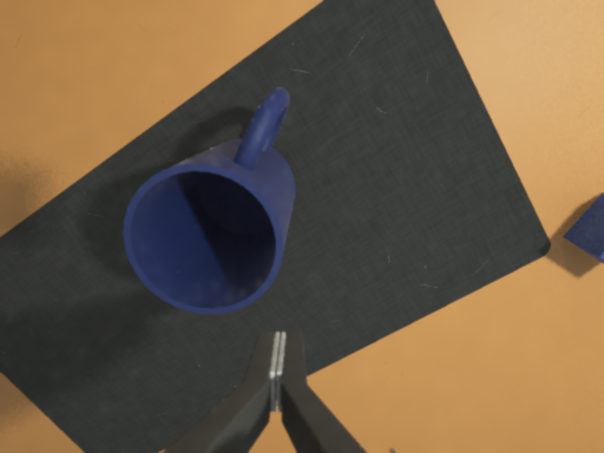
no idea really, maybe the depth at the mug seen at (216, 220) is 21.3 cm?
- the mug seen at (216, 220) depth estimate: 26.5 cm.
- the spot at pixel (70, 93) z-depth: 24.6 cm.
